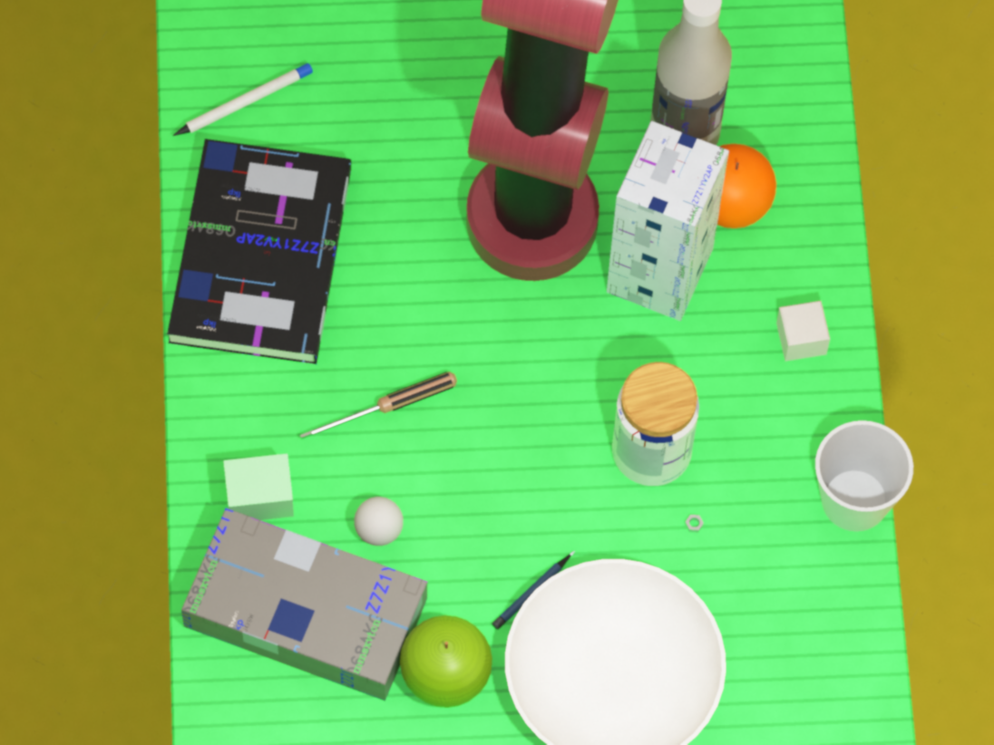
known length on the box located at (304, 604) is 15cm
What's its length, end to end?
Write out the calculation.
Physical size = 15.0 cm (as stated)
There's nothing to calculate: the length is 15.0 cm.
